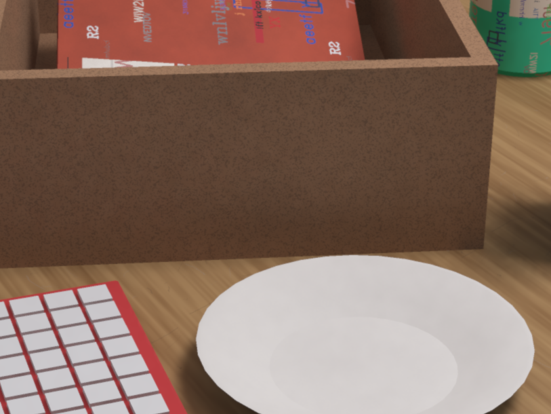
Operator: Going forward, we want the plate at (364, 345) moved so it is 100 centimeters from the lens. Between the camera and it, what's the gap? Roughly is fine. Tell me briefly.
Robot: The camera is separated from the plate at (364, 345) by 79 centimeters.
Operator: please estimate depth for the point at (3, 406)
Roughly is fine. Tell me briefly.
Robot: The range from the camera to the point at (3, 406) is 73 centimeters.
